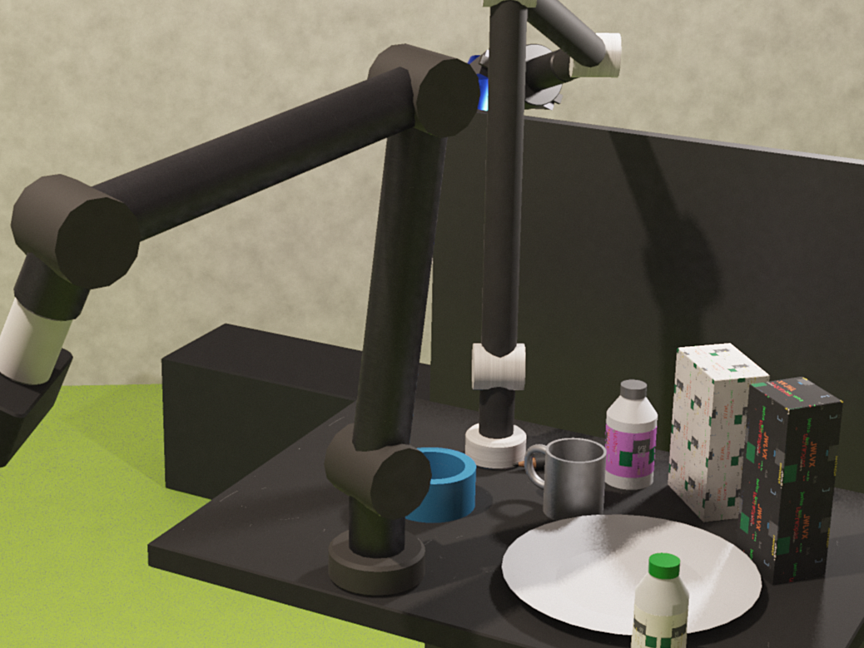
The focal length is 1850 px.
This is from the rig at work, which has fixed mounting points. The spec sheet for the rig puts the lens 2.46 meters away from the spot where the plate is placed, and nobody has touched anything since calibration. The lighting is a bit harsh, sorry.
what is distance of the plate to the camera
2.46 meters

